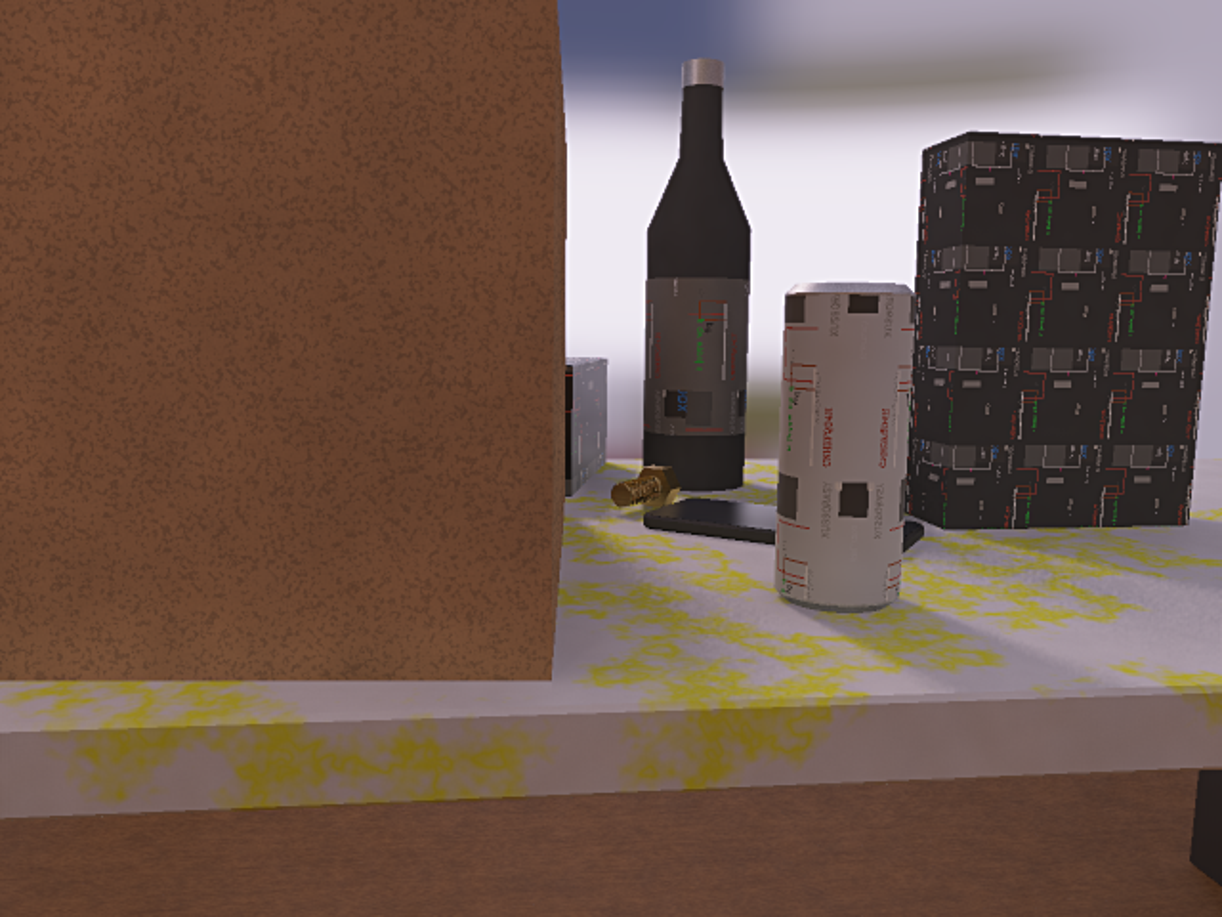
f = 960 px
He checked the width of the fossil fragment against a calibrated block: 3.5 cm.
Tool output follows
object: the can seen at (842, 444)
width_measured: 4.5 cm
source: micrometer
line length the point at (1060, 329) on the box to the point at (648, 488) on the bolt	22.9 cm.
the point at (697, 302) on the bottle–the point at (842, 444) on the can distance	26.9 cm.
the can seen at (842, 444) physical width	4.5 cm.
